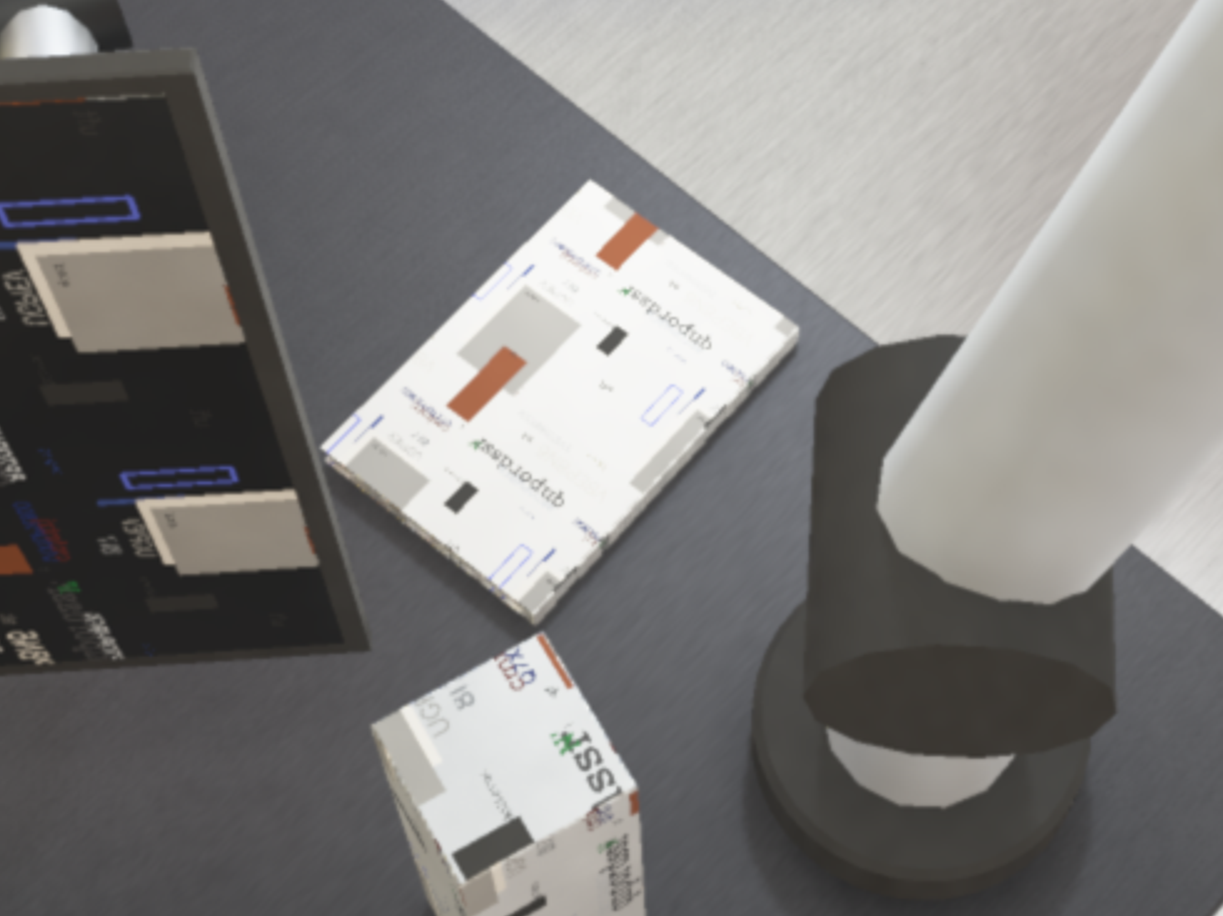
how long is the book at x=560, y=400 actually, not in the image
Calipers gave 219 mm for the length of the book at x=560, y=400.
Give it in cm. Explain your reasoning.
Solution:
True size = 21.9 cm (your figure)
Answer: 21.9 cm
